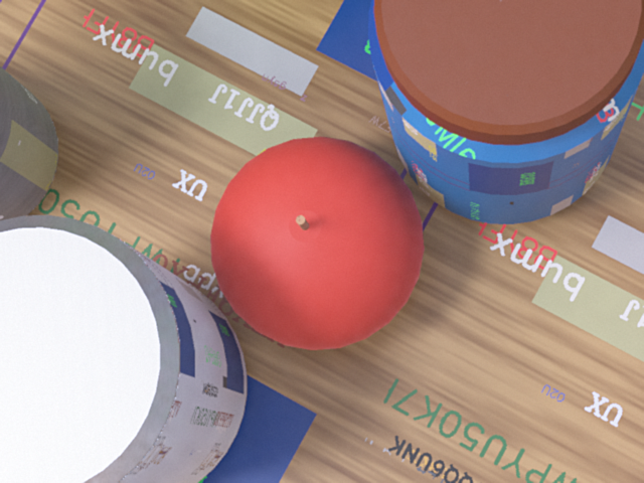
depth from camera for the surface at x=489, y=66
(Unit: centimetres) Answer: 34.6 cm
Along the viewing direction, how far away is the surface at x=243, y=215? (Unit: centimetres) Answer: 41 cm
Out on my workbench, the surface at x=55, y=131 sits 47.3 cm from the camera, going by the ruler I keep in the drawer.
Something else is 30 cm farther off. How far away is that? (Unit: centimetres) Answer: 77.3 cm
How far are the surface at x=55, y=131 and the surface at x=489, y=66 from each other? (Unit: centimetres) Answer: 18.1 cm
